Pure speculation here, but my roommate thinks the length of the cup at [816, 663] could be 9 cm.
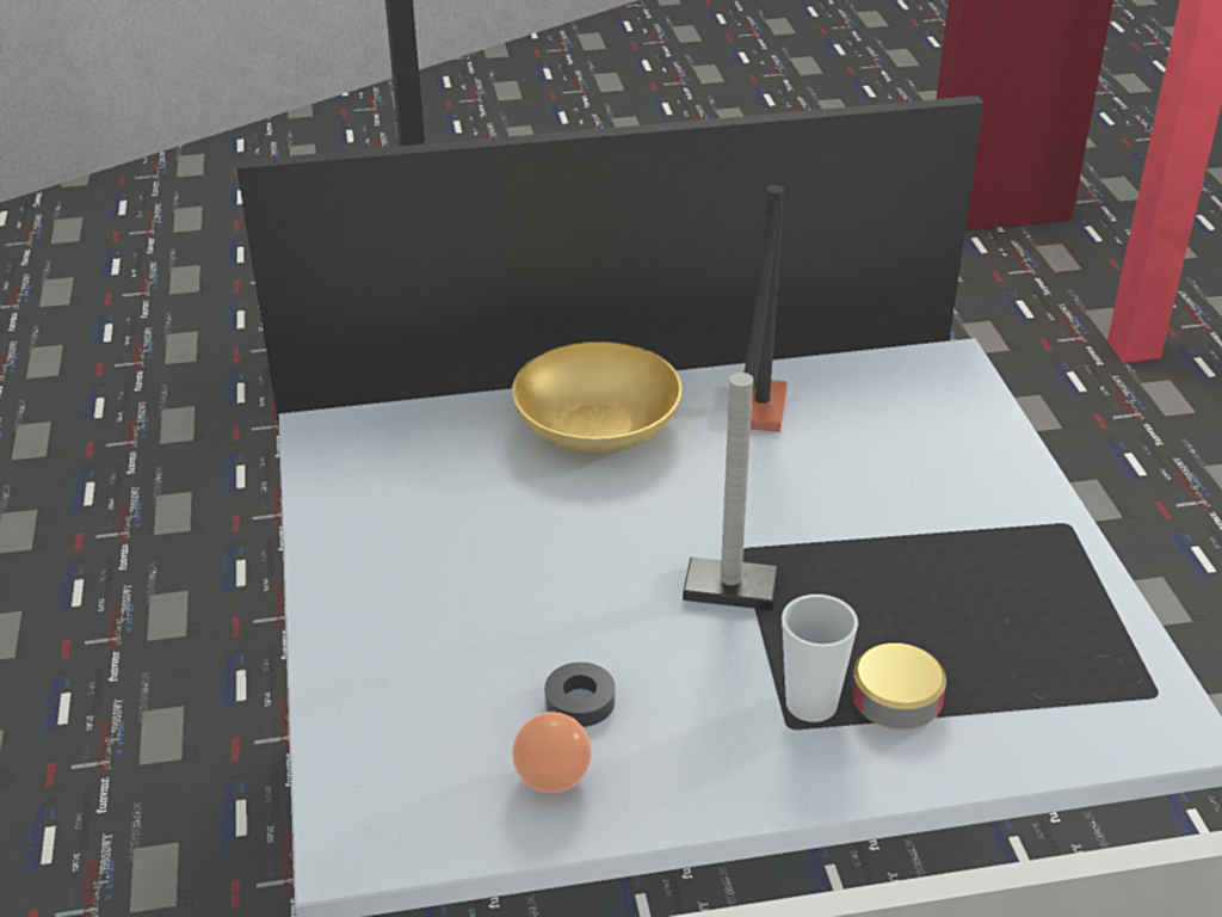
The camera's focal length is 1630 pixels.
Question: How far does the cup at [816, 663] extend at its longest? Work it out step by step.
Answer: Distance ~ 149.9 cm
Edge pixels: (819, 595), (819, 720)
Size in pixels = 720 - 595 = 125 px
Real size = distance * size in pixels / focal length = 149.9 * 125 / 1630 = 11.5 cm
